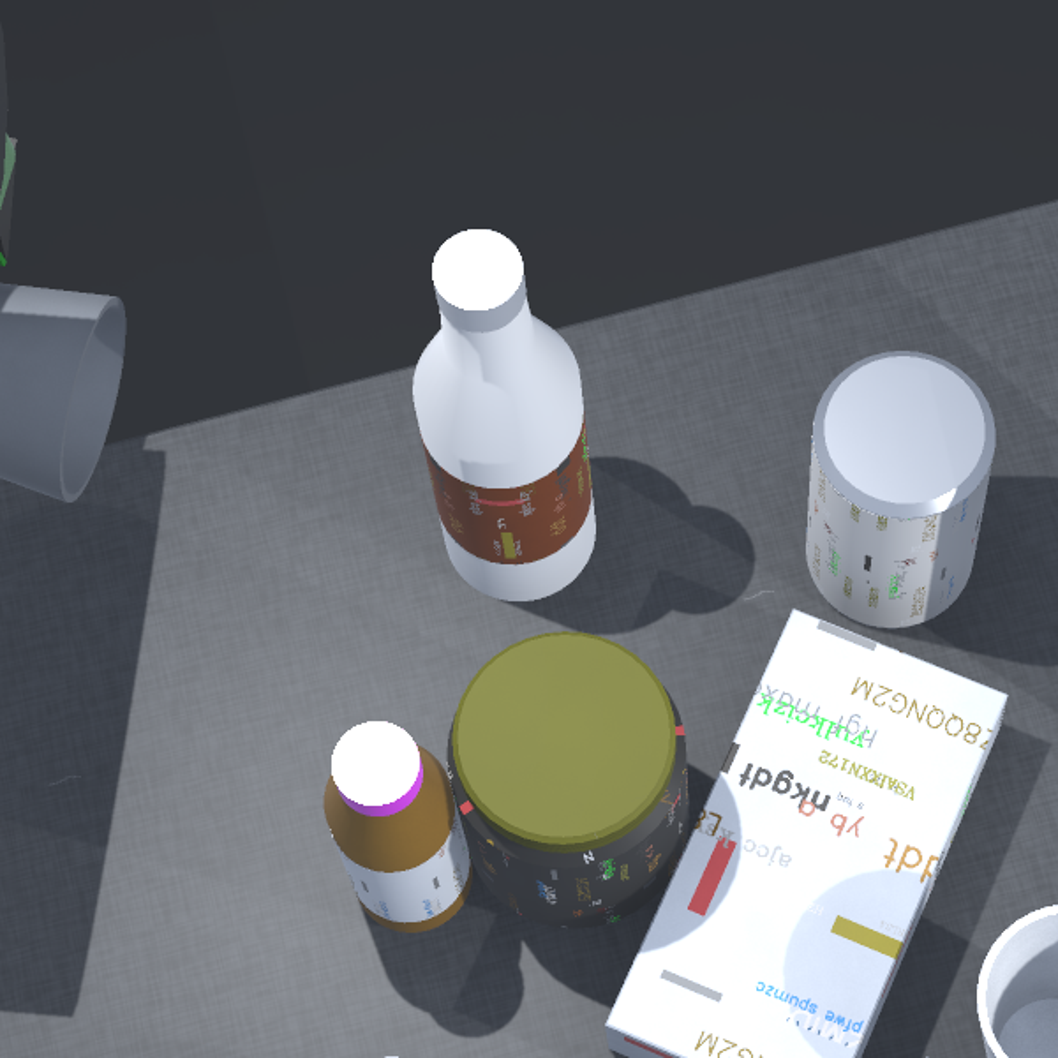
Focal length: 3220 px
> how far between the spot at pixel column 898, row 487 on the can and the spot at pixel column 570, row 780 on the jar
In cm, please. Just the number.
15.7
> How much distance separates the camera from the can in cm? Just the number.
115.1
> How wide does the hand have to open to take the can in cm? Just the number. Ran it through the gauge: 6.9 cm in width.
6.9
